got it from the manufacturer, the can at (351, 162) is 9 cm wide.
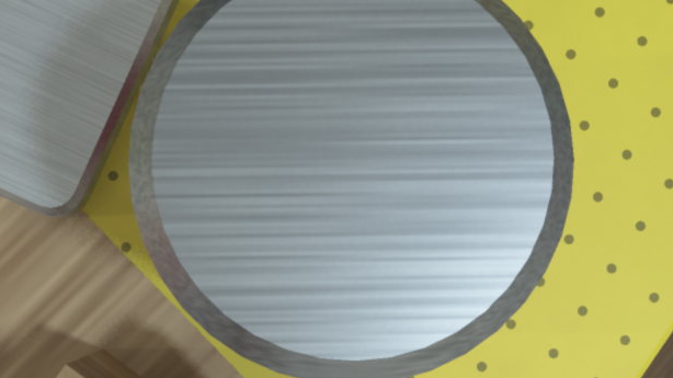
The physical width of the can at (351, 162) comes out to 9 cm.
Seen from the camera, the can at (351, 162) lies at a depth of 20.4 cm.
